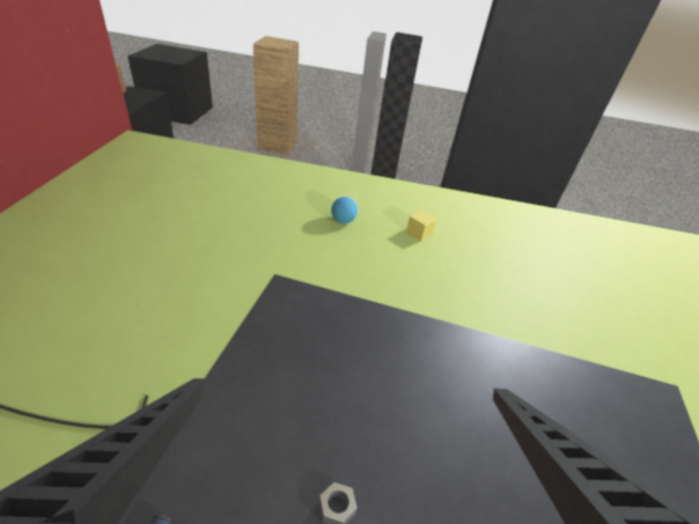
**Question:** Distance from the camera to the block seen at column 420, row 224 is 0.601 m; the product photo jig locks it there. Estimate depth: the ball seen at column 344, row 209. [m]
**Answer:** Depth: 0.6 m.

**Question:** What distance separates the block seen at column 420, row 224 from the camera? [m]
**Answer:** Depth: 0.601 m.

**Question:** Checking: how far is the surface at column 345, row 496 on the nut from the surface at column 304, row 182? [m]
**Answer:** Straight line: 0.51 m.

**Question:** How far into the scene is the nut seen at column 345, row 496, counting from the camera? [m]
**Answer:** It's 0.319 m away.

